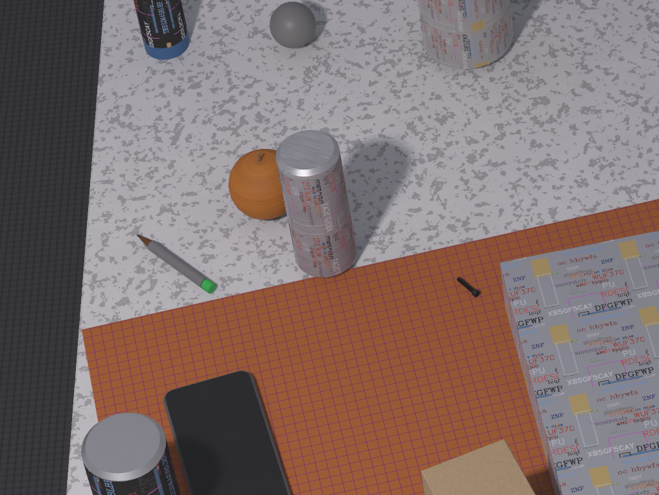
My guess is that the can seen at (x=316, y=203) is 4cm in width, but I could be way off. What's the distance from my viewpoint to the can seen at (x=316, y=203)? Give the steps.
Physical size: about 5.2 cm
Endpoints: (286, 209), (347, 198)
Size in pixels = sqrt((347 - 286)^2 + (209 - 198)^2) = 62 px
Focal length: about 2870 px
Distance from the camera = focal length * physical size / size in pixels = 2870 * 5.2 / 62 = 240.7 cm
